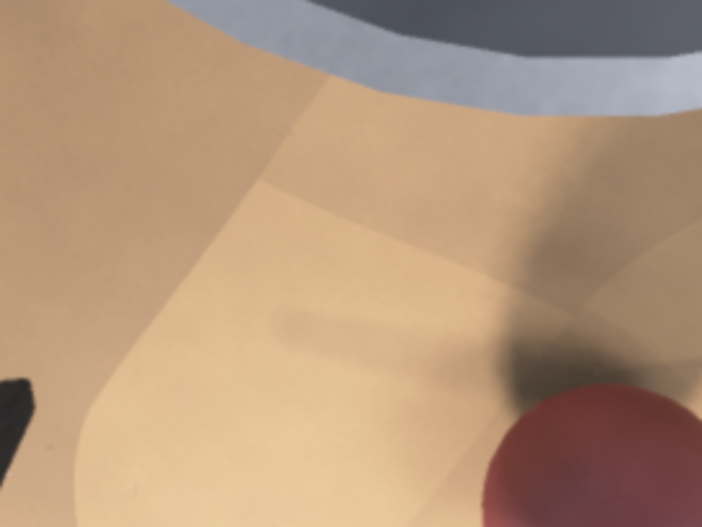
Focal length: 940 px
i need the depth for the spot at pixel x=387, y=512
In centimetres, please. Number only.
17
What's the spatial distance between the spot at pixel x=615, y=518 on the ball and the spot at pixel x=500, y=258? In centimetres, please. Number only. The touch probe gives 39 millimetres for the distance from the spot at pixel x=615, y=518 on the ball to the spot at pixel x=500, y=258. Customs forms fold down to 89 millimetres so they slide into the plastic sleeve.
3.9
